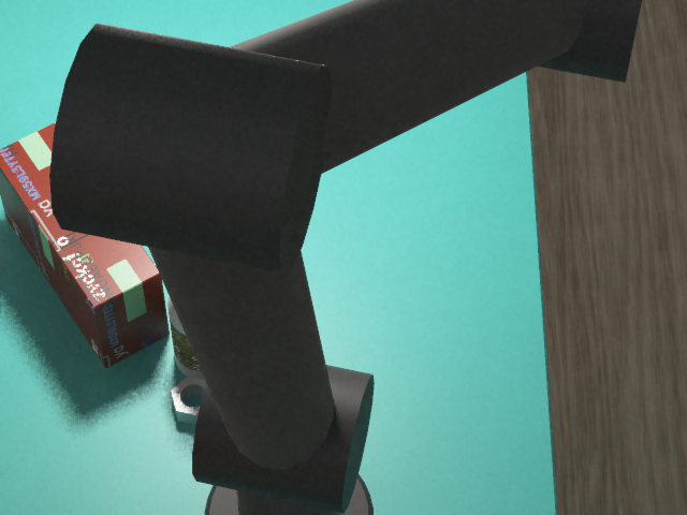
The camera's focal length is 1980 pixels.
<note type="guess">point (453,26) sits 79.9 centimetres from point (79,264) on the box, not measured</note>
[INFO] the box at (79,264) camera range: 153.4 centimetres
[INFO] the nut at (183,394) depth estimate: 156.7 centimetres
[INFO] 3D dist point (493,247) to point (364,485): 26.3 centimetres
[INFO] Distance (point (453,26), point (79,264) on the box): 57.8 centimetres
